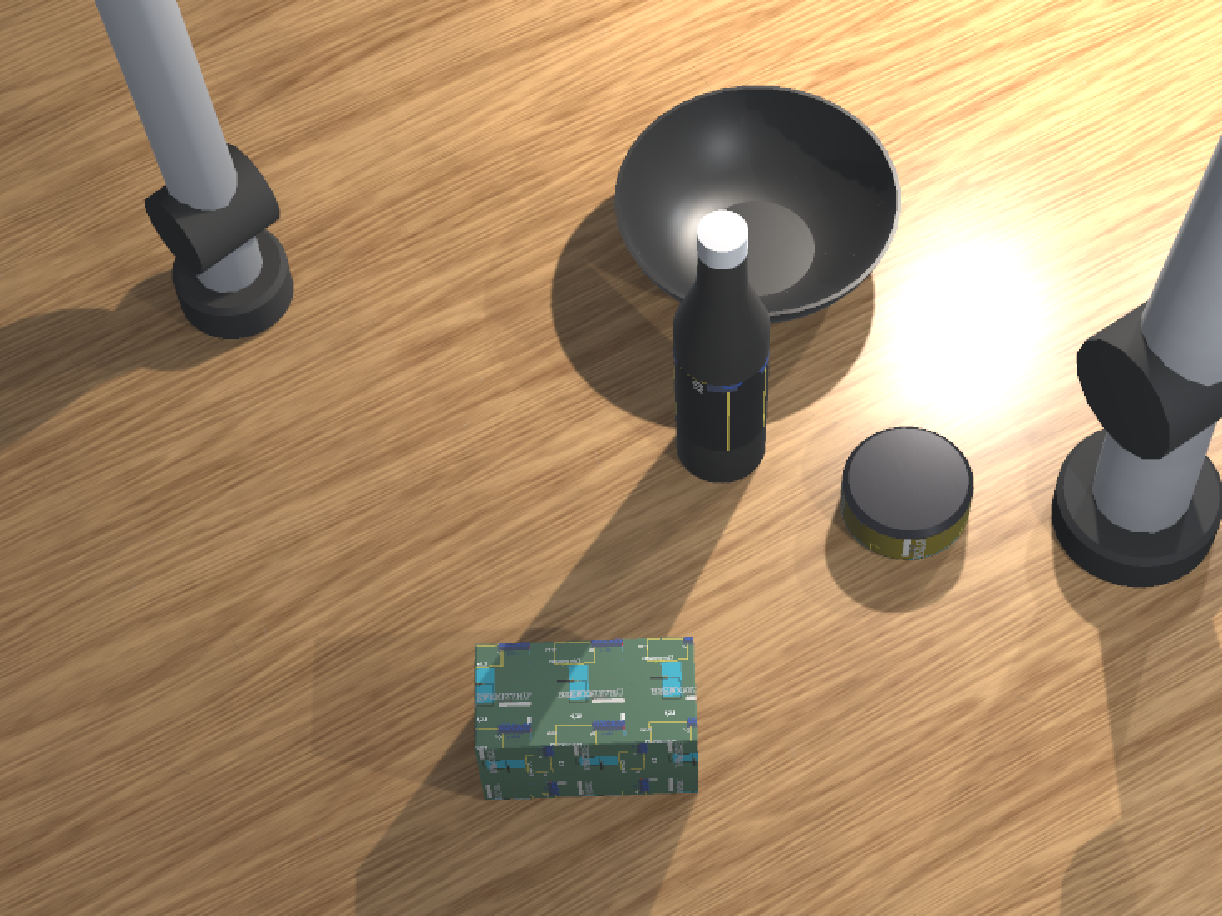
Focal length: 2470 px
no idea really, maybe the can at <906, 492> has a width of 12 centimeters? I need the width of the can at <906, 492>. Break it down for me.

Distance ~ 158.4 cm
Opposite edges: (842, 493), (971, 493)
Apparent size = 971 - 842 = 129 px
Physical size = distance * apparent size / focal length = 158.4 * 129 / 2470 = 8.3 cm
